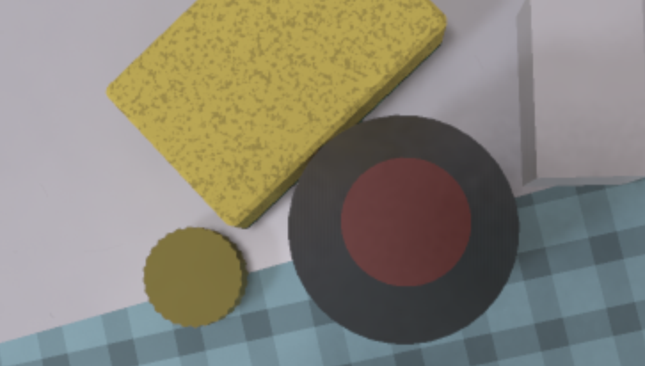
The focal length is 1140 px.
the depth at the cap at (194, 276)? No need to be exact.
42 centimetres

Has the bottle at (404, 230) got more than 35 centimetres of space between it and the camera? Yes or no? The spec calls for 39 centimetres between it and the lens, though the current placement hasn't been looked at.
No

